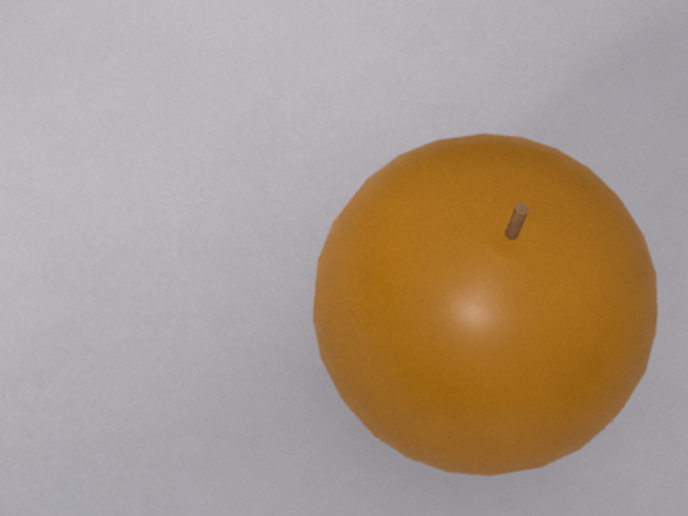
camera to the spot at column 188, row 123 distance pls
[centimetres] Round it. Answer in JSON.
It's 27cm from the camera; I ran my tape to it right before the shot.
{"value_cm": 27}
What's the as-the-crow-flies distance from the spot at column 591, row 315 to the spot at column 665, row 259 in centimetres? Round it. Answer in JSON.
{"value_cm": 7}
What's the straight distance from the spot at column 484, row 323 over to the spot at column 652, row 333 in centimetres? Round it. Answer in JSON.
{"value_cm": 3}
